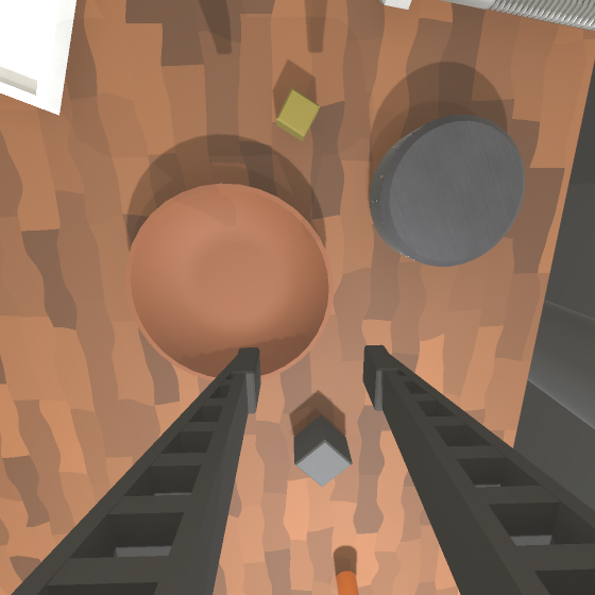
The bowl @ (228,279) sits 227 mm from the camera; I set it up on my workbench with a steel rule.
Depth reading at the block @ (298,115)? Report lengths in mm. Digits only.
186
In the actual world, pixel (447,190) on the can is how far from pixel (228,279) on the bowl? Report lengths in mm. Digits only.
149
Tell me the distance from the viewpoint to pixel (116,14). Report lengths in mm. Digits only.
185
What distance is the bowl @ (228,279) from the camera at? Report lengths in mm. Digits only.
227
